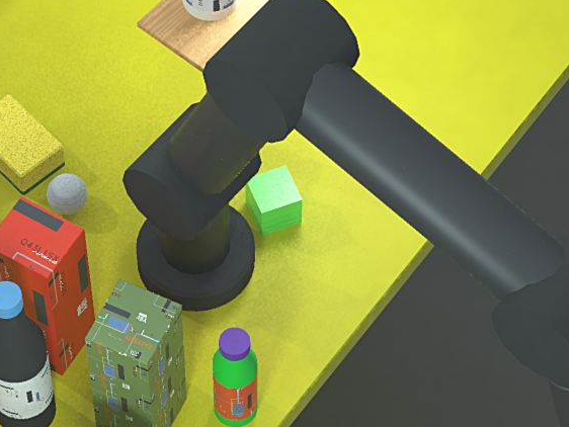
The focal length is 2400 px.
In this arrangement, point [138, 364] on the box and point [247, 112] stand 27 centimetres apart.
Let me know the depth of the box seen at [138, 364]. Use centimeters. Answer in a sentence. The camera is 204 centimetres from the box seen at [138, 364].
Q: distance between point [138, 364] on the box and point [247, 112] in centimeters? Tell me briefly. Straight line: 27 centimetres.
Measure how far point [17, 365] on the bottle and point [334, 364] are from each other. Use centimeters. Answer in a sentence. It comes to 33 centimetres.
